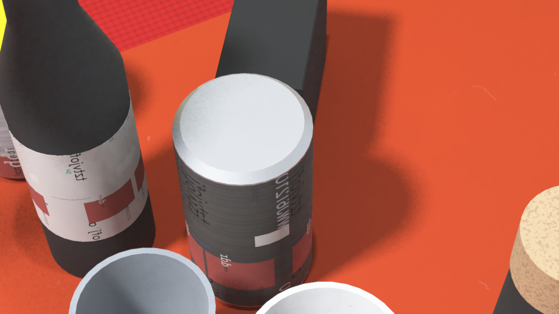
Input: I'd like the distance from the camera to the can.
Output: 0.513 m
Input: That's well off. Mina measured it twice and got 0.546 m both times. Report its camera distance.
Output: 0.546 m
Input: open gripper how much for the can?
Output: 0.068 m
